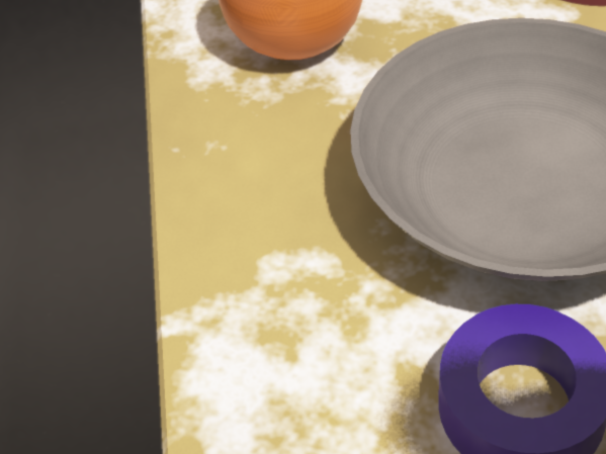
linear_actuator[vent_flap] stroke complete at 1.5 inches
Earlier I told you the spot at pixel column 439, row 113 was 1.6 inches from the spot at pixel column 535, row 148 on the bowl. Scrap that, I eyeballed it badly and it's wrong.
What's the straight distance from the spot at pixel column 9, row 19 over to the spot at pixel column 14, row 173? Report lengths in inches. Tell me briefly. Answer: 14.3 inches
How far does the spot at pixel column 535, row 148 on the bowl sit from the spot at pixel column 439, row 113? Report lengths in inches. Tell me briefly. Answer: 1.7 inches
